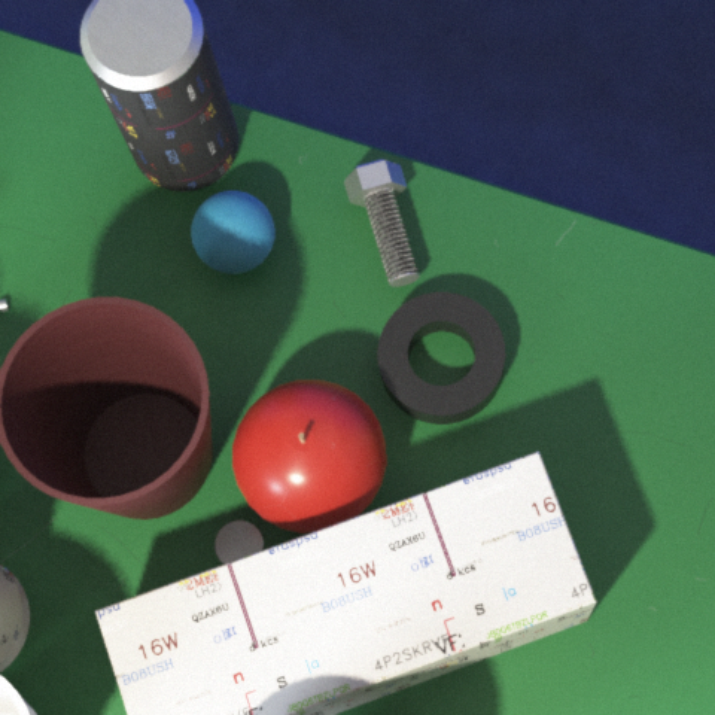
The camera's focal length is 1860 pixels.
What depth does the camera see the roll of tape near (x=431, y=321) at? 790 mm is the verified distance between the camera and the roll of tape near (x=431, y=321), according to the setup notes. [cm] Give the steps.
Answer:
Distance from the camera ≈ 79.0 cm, as given
So the depth is 79.0 cm.
